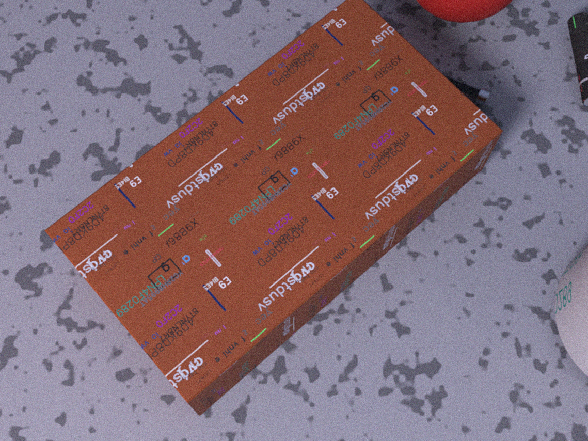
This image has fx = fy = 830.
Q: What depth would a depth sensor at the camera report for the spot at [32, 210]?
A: 42.1 cm
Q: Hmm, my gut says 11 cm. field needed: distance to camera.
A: 42.1 cm
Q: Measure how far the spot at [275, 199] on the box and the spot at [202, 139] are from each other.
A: 4.5 cm
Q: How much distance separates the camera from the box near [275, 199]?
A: 37.2 cm
